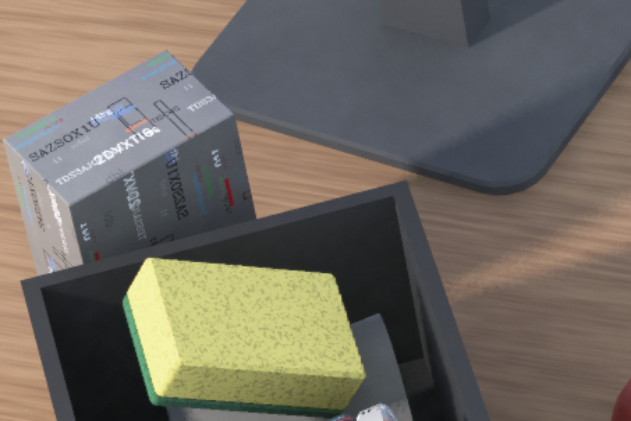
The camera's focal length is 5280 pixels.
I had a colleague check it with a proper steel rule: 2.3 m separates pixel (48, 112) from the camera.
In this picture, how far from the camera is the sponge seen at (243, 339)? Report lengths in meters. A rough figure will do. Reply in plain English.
Along the camera's viewing axis, the sponge seen at (243, 339) is 2 m out.
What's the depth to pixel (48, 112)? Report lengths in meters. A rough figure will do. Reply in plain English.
In camera coordinates, pixel (48, 112) has a depth of 2.3 m.
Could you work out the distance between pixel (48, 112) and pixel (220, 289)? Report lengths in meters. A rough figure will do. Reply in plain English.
The segment joining pixel (48, 112) and pixel (220, 289) has a length of 0.3 m.
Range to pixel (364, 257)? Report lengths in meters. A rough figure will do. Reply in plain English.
Along the camera's viewing axis, pixel (364, 257) is 2.1 m out.
